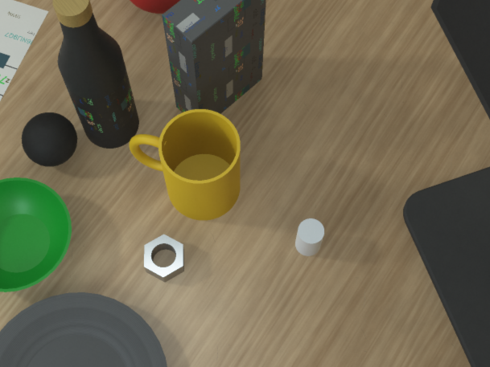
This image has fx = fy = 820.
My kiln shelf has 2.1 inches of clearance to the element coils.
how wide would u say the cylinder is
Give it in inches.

That'd be about 1 inch.

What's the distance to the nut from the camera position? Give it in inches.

Looks like 32.2 inches.

